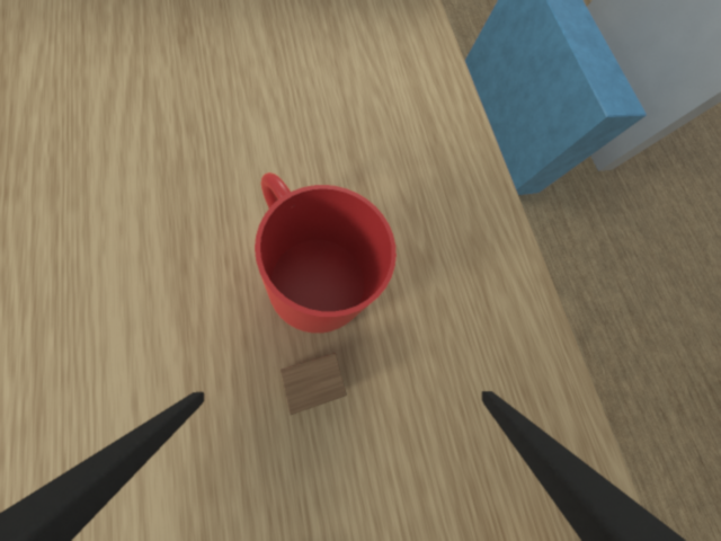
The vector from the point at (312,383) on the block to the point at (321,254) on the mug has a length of 110 mm.
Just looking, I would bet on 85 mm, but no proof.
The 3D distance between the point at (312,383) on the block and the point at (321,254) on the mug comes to 110 mm.
